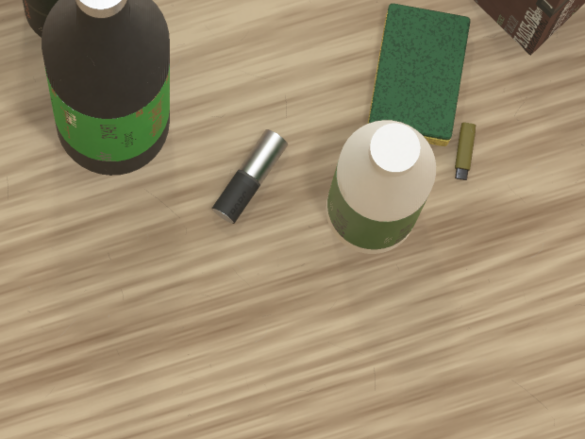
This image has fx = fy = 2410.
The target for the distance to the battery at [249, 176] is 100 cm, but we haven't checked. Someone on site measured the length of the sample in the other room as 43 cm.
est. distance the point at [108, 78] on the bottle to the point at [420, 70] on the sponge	28 cm
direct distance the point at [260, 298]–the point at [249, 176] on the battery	8 cm
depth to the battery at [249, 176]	159 cm
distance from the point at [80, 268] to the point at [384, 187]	24 cm
